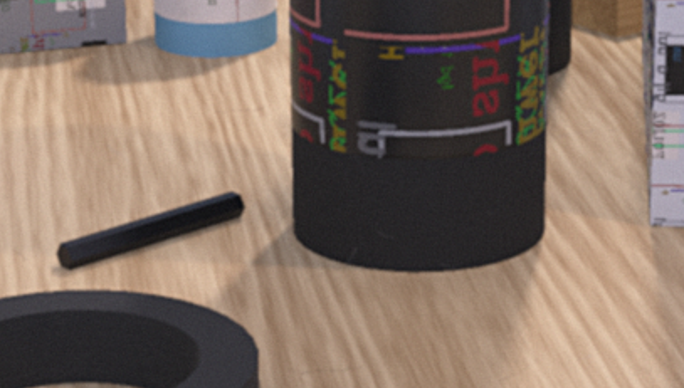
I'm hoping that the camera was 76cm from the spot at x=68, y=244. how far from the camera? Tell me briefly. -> The spot at x=68, y=244 is at a depth of 91.5cm.
